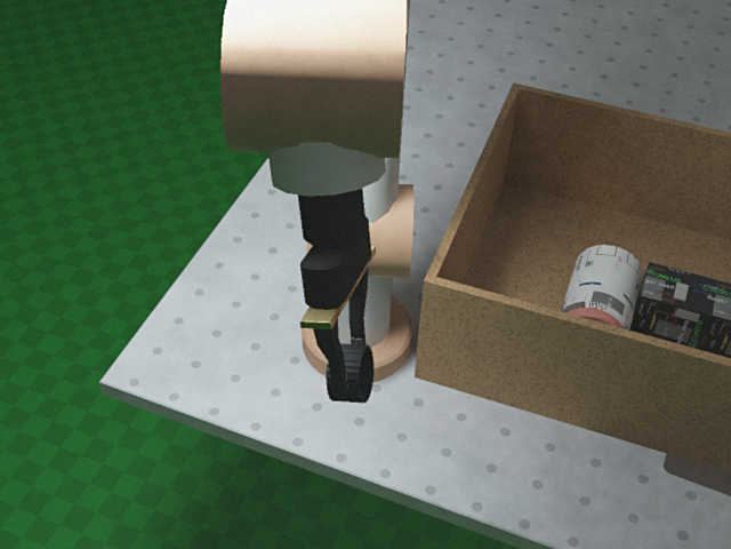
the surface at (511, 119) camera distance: 1370 mm.
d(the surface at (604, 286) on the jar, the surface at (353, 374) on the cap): 566 mm.
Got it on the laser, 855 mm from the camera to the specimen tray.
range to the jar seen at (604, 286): 1224 mm.
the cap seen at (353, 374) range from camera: 747 mm.
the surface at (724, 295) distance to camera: 1228 mm.
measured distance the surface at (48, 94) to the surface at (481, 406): 2194 mm.
